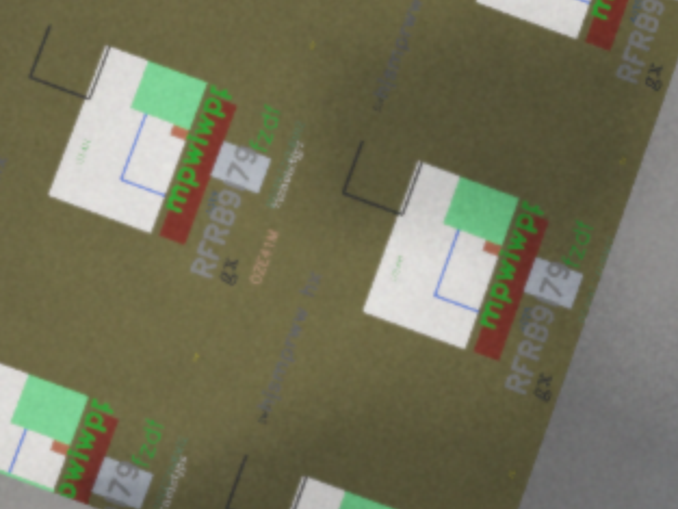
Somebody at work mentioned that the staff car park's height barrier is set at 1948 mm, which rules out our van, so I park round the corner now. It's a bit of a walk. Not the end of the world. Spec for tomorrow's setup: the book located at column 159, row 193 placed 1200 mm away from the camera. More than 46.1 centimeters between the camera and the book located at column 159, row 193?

no

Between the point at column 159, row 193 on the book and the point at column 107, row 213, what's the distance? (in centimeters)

roughly 1 centimeter

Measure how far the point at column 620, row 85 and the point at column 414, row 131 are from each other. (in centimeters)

roughly 3.8 centimeters

